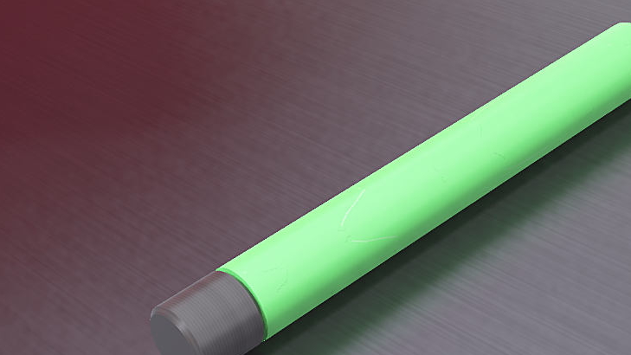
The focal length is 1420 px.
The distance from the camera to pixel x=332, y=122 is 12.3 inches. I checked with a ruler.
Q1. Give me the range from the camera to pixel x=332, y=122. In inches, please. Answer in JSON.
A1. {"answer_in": 12.3}

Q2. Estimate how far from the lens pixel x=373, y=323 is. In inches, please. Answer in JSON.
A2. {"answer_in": 9.8}

